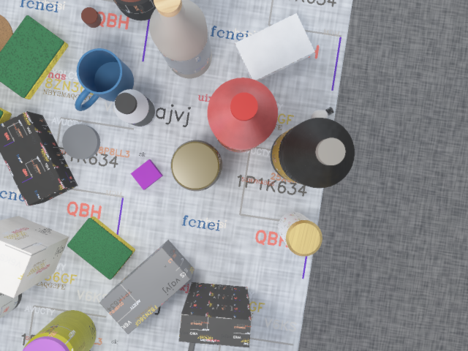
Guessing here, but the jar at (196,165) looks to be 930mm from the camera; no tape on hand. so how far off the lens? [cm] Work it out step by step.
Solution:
True size ≈ 7.5 cm
Opposite edges: (178, 147), (214, 183)
Size in the image = √((214 − 178)² + (183 − 147)²) = 51 px
Focal length ≈ 510 px
Distance = focal length × true size / size in the image = 510 × 7.5 / 51 = 75.0 cm
